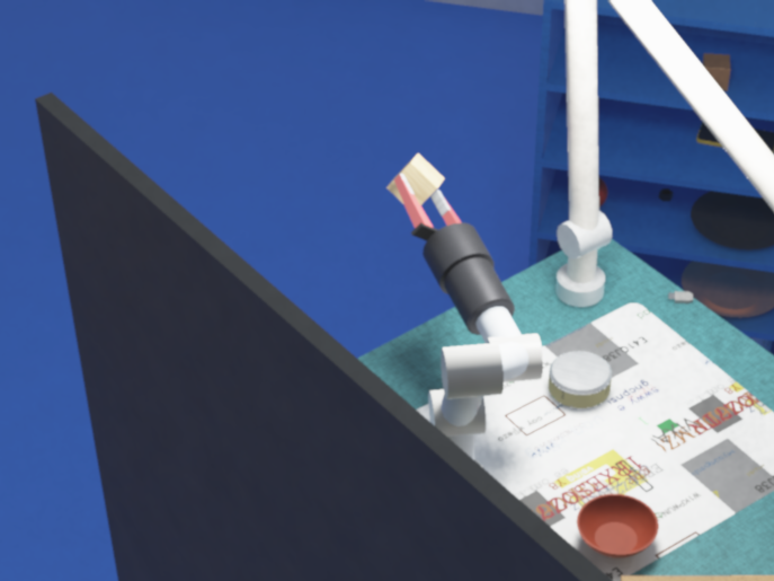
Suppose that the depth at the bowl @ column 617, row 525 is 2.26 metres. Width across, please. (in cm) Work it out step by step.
Distance from the camera ≈ 226.0 cm (your figure)
Edges: (577, 525), (658, 525)
Apparent size = 658 − 577 = 81 px
Focal length ≈ 1810 px
Physical size = distance from the camera × apparent size / focal length = 226.0 × 81 / 1810 = 10.1 cm
